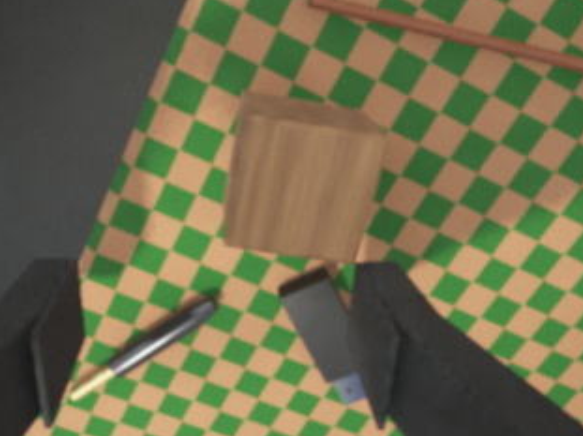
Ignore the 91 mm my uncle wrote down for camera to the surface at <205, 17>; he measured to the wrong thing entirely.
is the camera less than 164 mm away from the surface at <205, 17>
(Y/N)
Y
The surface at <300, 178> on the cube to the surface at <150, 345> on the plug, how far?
74 mm
